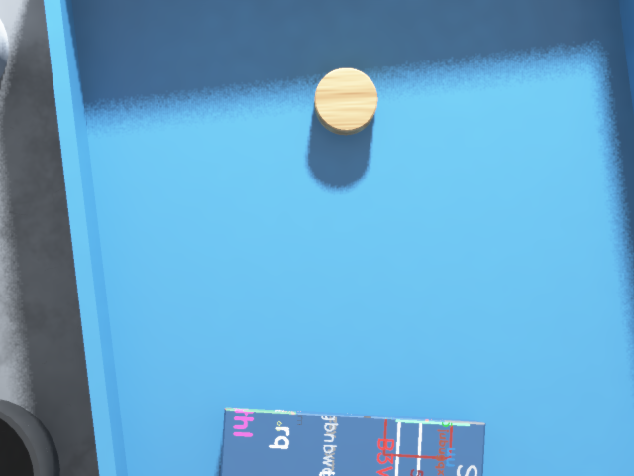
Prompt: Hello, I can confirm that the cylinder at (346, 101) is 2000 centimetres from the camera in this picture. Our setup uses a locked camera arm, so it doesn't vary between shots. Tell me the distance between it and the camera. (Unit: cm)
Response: 2000 centimetres can't be right. It looks like about 112.1 centimetres.

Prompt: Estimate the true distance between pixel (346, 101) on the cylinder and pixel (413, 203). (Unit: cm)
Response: ~6.5 centimetres

